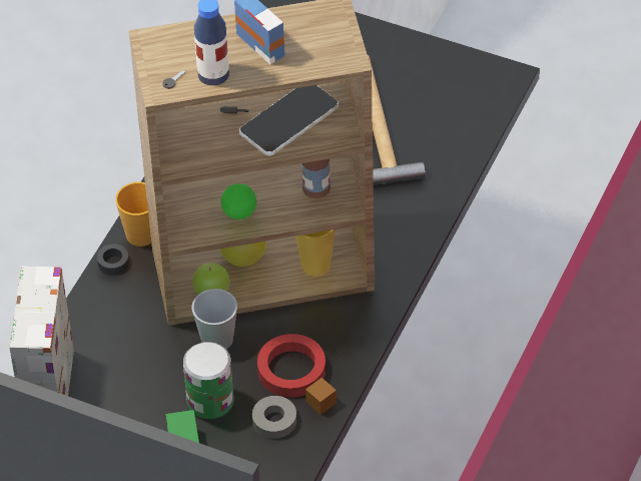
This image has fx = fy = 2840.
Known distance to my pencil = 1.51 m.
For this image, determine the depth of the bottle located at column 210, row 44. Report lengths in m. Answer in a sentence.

It's 4.15 m away.

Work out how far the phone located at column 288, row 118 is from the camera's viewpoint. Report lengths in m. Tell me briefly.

Approximately 4.39 m.

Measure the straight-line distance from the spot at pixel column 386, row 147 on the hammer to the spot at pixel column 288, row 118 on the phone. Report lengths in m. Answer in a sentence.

My estimate is 0.44 m.

